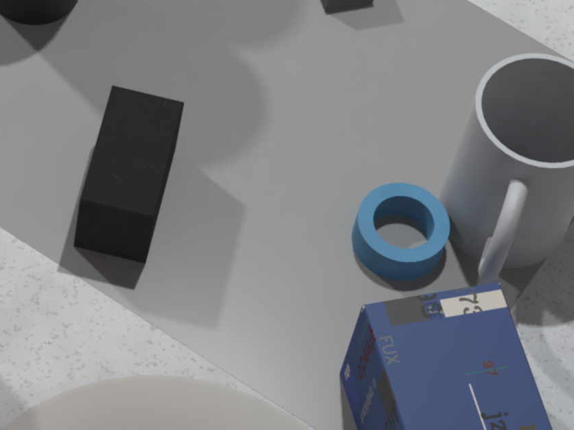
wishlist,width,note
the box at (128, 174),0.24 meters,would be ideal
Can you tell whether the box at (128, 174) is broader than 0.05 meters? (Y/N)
N

